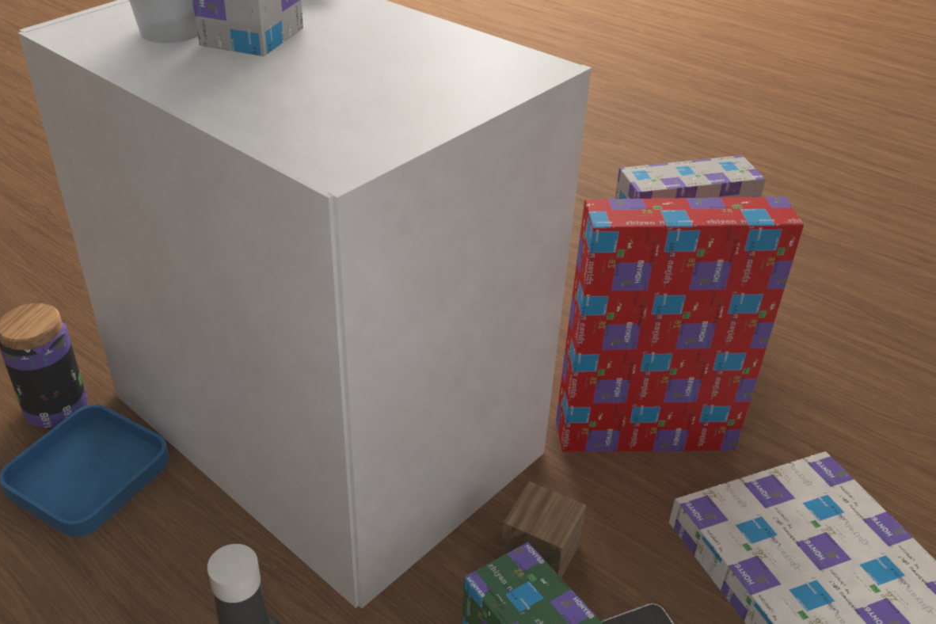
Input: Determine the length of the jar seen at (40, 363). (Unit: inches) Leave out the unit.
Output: 5.5
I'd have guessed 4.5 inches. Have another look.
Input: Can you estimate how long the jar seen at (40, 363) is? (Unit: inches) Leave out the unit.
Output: 5.5
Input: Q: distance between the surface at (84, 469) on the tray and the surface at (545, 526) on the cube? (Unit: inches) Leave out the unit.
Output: 19.8
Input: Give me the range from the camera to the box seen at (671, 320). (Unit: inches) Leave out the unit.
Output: 35.9
